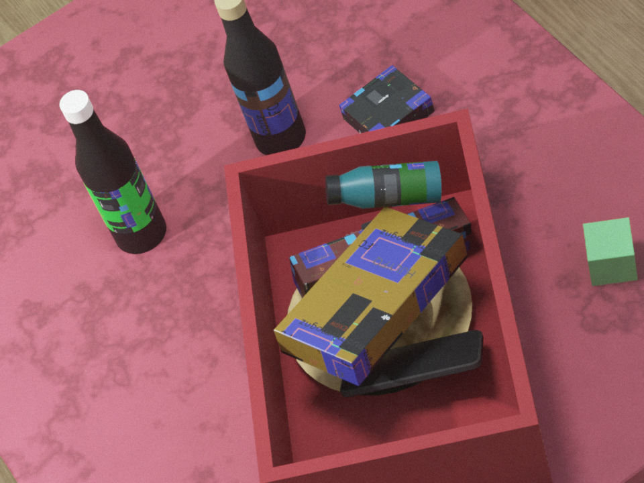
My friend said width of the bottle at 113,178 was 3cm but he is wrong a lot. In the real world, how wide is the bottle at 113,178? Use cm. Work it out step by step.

Distance ≈ 188.2 cm
Endpoints: (85, 183), (134, 159)
Apparent size = √((134 − 85)² + (183 − 159)²) = 55 px
Focal length ≈ 1790 px
Actual size = distance × apparent size ÷ focal length = 188.2 × 55 ÷ 1790 = 5.8 cm
